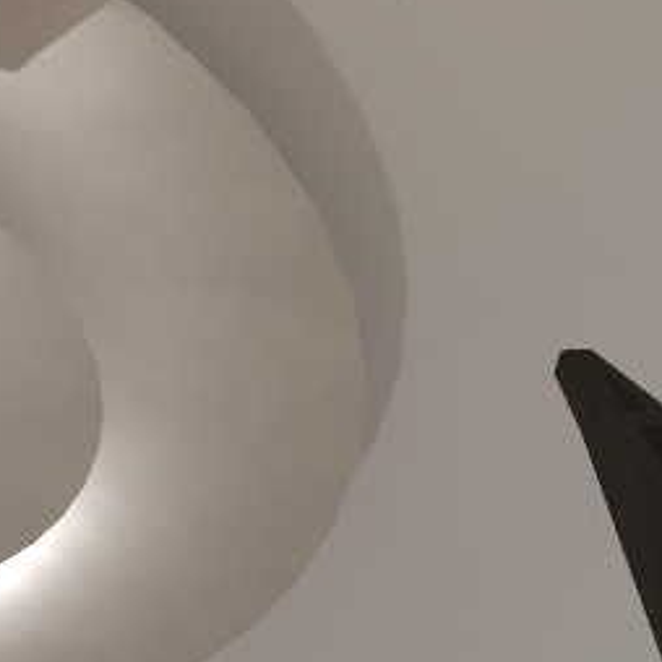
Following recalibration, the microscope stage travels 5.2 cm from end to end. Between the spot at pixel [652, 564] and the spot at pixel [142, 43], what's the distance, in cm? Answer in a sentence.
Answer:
The 3D distance between the spot at pixel [652, 564] and the spot at pixel [142, 43] comes to 9.6 cm.
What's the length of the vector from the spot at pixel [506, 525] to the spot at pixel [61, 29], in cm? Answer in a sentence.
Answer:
The straight-line distance between the spot at pixel [506, 525] and the spot at pixel [61, 29] is 17.4 cm.
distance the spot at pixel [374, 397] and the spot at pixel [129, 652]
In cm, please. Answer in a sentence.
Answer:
Between the spot at pixel [374, 397] and the spot at pixel [129, 652], the distance is 9.6 cm.
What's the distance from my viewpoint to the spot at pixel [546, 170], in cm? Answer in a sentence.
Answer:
Relative to the camera, the spot at pixel [546, 170] sits at a depth of 19.1 cm.
